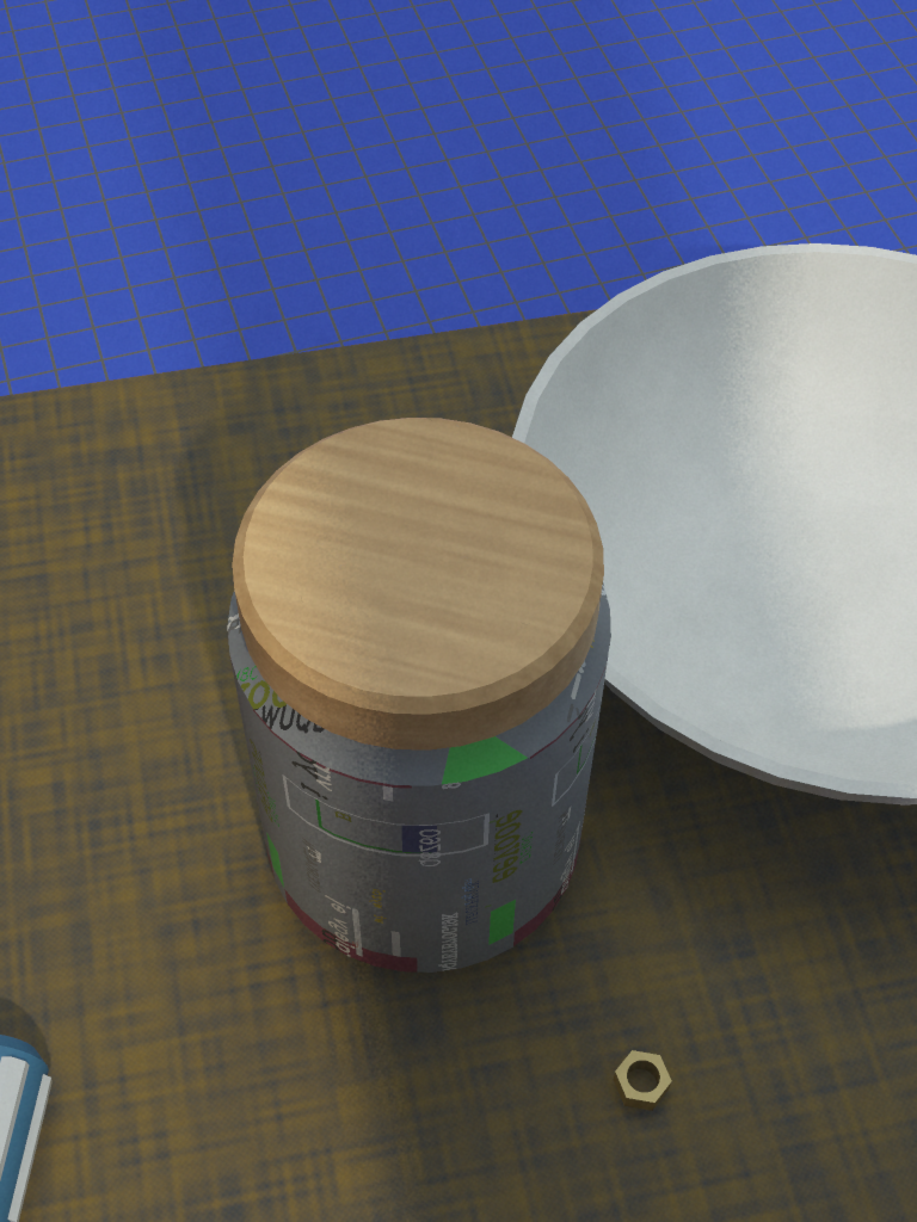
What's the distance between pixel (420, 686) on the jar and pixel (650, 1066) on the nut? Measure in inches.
4.4 inches
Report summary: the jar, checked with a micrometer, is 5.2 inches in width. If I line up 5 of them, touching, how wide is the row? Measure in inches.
26 inches
